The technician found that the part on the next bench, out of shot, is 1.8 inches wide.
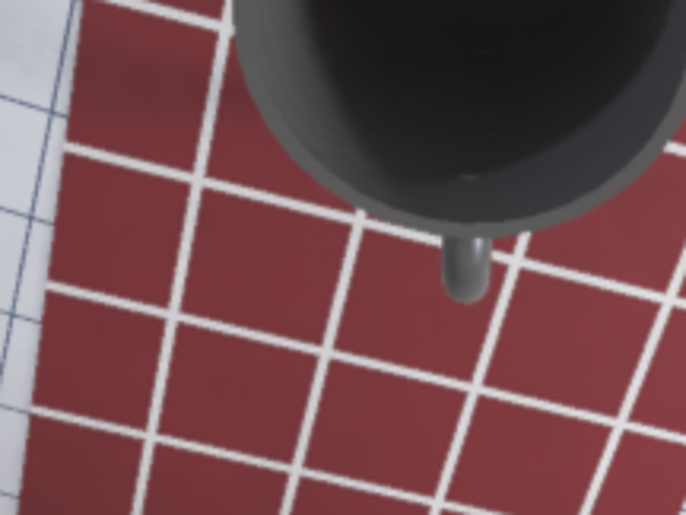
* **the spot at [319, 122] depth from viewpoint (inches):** 8.1
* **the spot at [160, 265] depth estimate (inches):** 13.7
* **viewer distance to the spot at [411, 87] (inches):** 9.7
